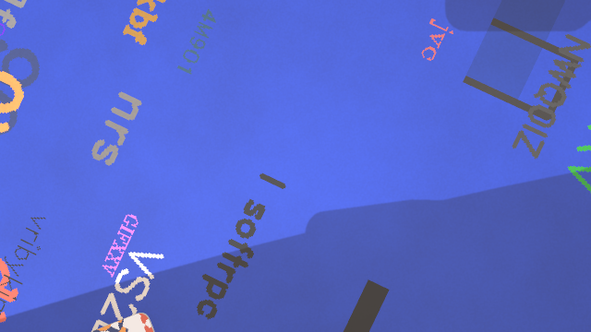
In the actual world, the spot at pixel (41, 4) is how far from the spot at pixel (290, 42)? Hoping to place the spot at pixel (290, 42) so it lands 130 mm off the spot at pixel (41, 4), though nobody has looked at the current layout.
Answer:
about 89 mm
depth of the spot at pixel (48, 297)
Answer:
about 131 mm
